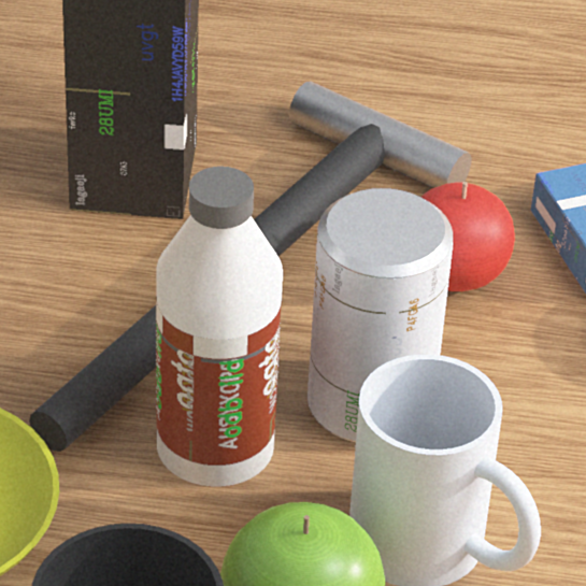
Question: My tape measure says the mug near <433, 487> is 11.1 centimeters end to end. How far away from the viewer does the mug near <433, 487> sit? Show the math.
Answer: True size ≈ 11.1 cm (as stated)
Edges: (393, 360), (463, 575)
Size in the image = √((463 - 393)² + (575 - 360)²) = 226 px
Focal length ≈ 2340 px
Depth = focal length · true size / size in the image = 2340 · 11.1 / 226 = 114.9 cm
